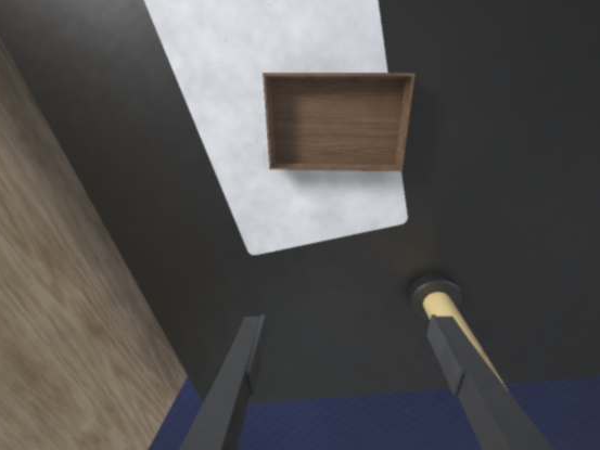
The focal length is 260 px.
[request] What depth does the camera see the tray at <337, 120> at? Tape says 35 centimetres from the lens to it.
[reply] 35 centimetres
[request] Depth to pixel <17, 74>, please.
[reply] 47 centimetres
